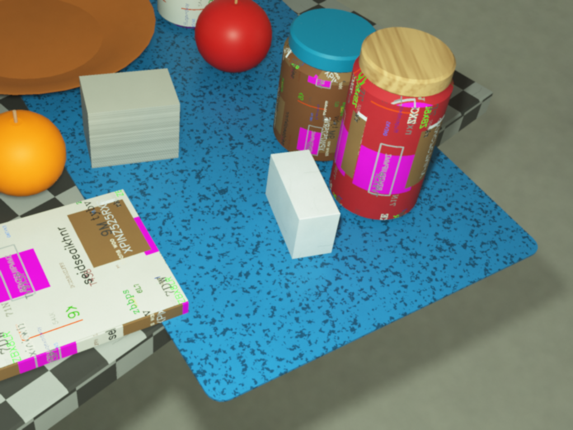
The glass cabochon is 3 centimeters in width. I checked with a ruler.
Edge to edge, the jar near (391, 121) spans 7 centimeters.
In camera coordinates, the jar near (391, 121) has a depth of 58 centimeters.
